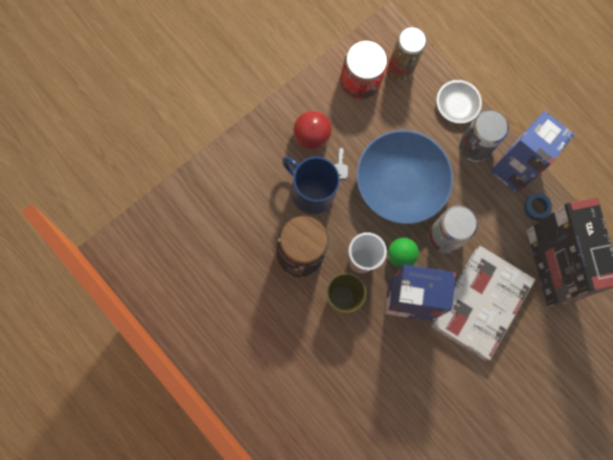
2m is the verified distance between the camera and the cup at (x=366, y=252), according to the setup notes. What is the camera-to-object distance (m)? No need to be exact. 2m
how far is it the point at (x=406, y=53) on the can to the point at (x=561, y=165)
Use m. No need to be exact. 1.5m
